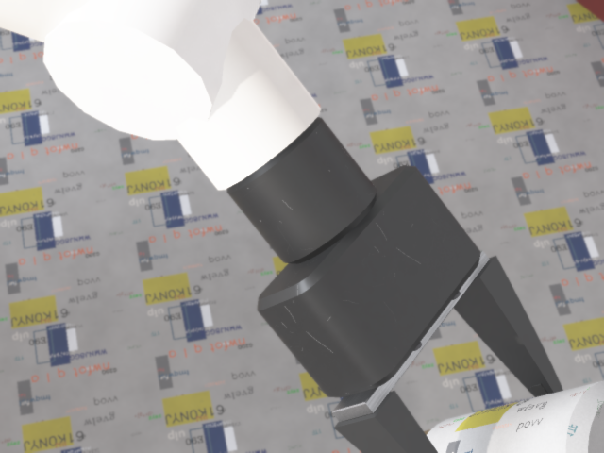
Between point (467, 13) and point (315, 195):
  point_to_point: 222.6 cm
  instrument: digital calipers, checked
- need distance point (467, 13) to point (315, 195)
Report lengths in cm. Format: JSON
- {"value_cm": 222.6}
